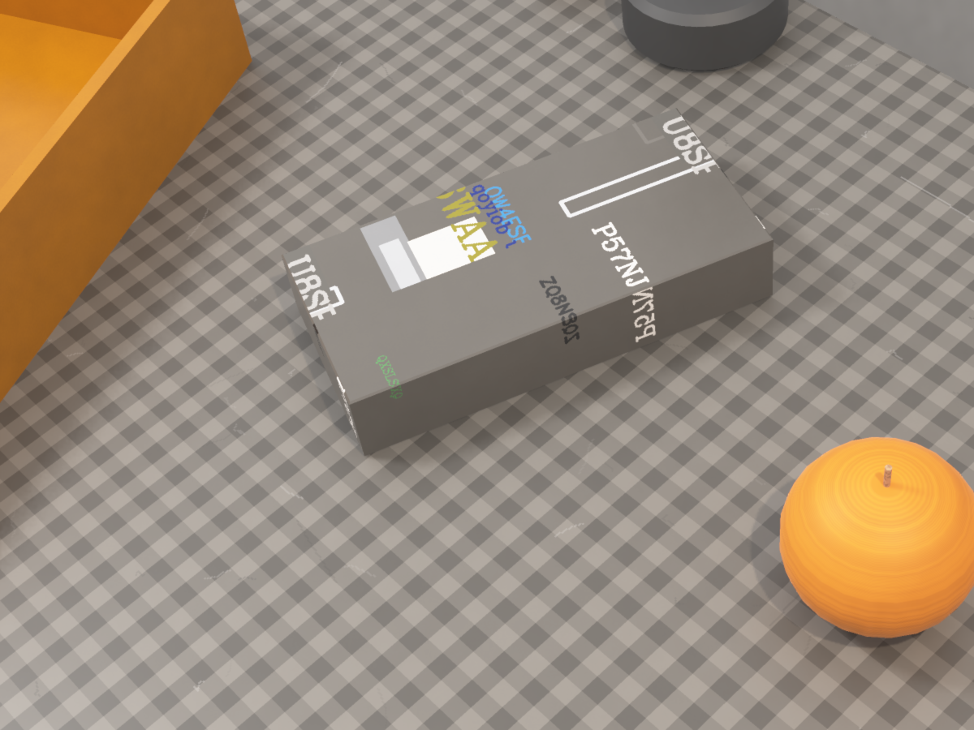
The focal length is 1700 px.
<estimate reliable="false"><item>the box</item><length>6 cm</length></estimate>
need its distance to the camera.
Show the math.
Physical span ≈ 19.1 cm
Edge pixels: (320, 356), (738, 191)
Span in pixels = √((738 − 320)² + (356 − 191)²) = 449 px
Depth = focal length × physical span / span in pixels = 1700 × 19.1 / 449 = 72.3 cm
